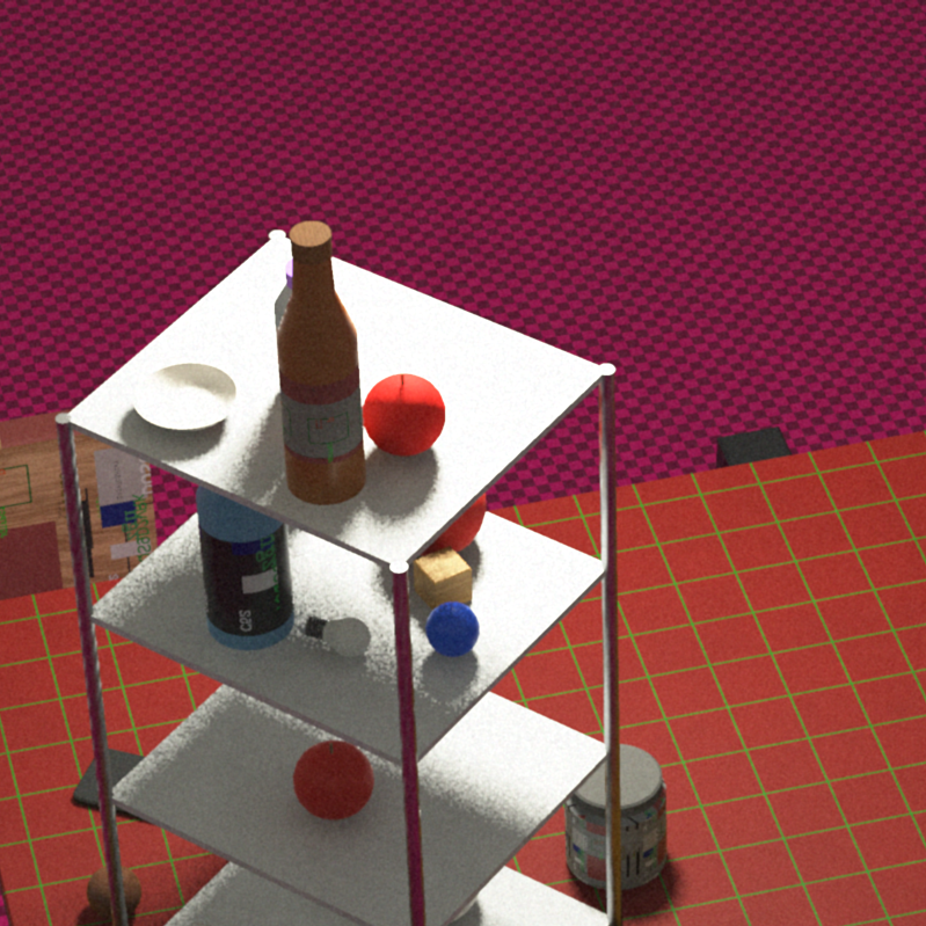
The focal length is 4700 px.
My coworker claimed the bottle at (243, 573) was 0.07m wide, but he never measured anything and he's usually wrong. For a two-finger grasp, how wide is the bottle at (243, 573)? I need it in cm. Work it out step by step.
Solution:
Depth ~ 363.9 cm
Endpoints: (201, 570), (290, 562)
Apparent size = sqrt((290 - 201)**2 + (570 - 562)**2) = 89 px
Actual size = depth * apparent size / focal length = 363.9 * 89 / 4700 = 6.9 cm
